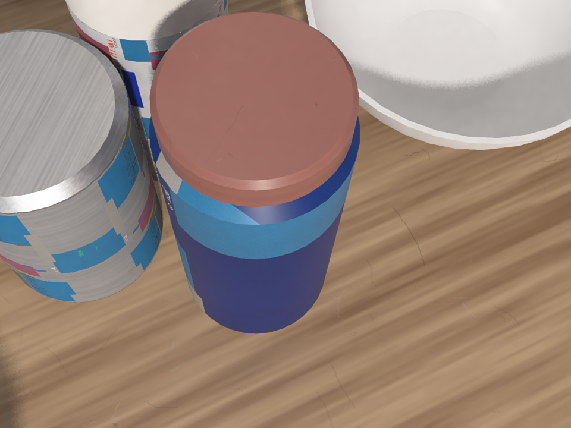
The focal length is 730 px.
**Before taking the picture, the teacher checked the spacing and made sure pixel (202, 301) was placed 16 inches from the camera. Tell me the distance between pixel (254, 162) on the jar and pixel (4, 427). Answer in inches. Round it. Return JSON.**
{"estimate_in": 10}

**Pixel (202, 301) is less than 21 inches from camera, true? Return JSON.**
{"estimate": true}

